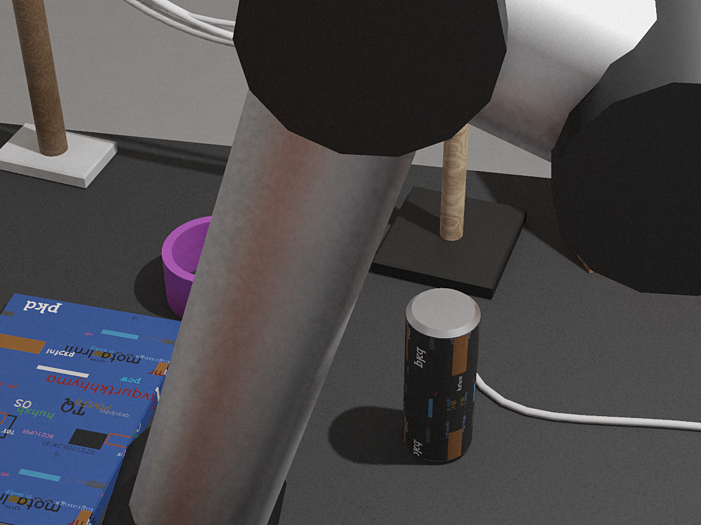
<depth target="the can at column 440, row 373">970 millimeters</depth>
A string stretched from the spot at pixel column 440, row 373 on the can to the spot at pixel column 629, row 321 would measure 254 millimeters.
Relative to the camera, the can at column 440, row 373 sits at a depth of 970 millimeters.
